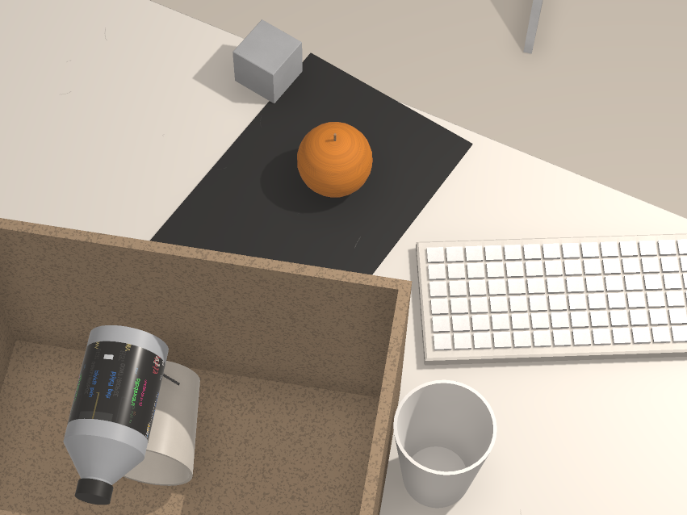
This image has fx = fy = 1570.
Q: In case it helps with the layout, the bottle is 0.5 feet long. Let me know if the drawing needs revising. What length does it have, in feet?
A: 0.5
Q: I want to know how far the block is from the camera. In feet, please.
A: 5.3
